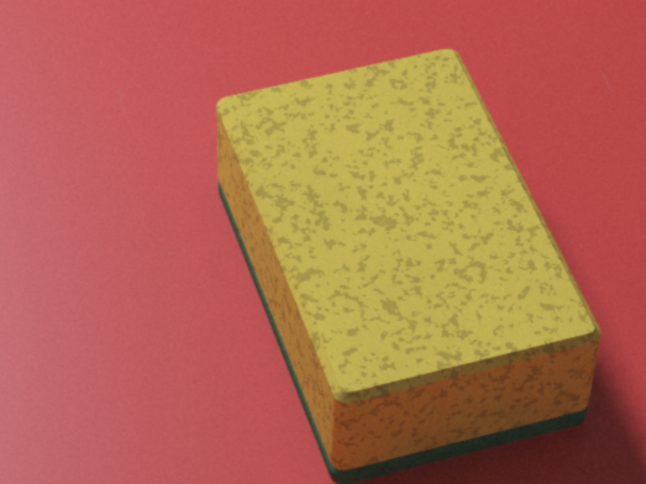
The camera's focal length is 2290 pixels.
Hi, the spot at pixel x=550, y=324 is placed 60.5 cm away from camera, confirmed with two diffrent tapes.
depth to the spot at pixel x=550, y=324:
60.5 cm
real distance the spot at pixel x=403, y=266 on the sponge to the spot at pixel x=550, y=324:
4.3 cm
